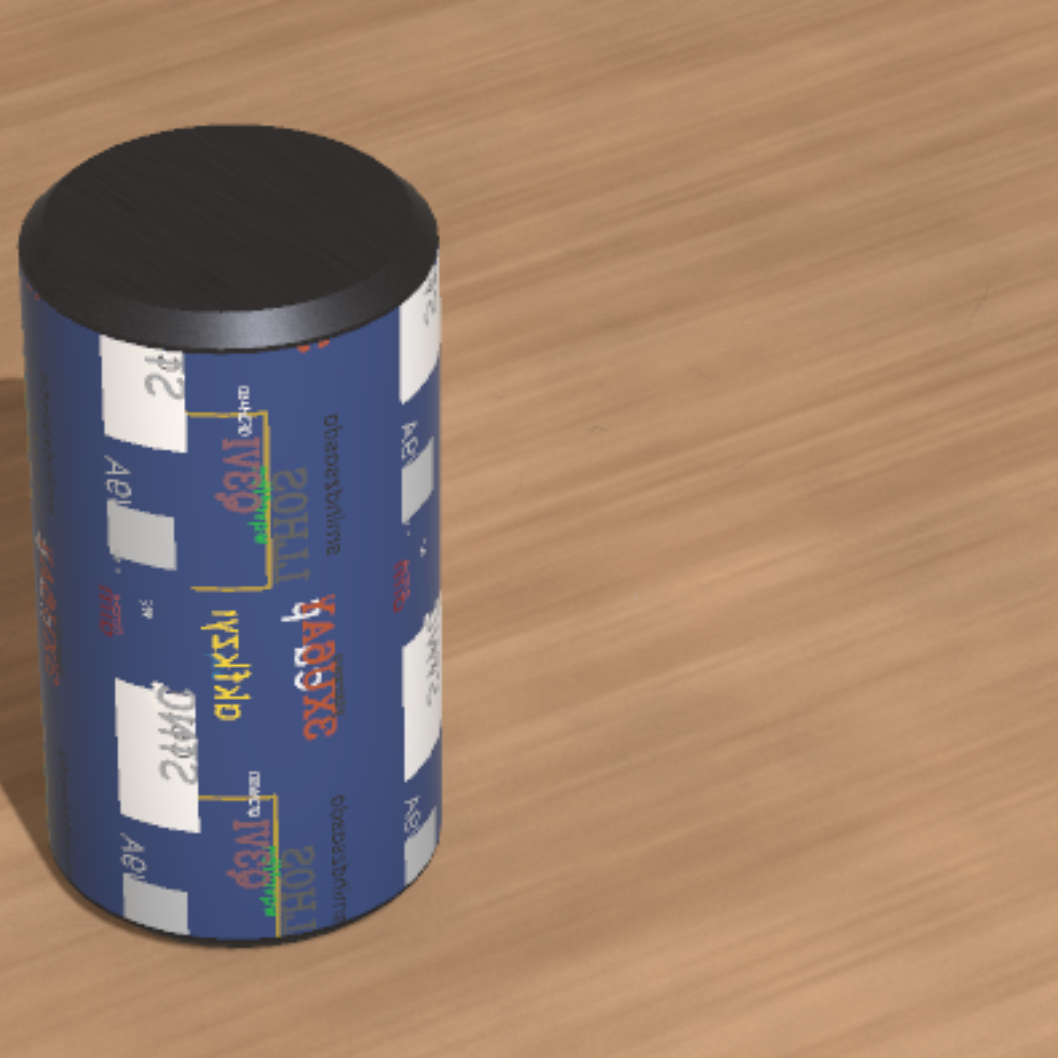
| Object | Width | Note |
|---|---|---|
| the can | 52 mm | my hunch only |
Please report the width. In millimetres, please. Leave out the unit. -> 65
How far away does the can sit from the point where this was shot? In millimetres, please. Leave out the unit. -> 930
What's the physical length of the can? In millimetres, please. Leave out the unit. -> 134
